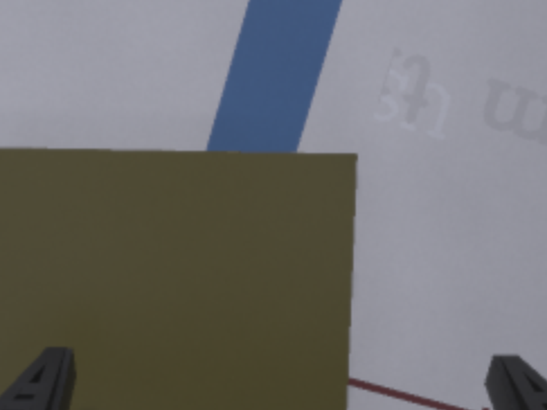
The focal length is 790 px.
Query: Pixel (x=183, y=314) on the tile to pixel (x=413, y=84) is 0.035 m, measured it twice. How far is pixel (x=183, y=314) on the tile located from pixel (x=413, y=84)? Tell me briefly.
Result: The distance from pixel (x=183, y=314) on the tile to pixel (x=413, y=84) is 0.035 m.
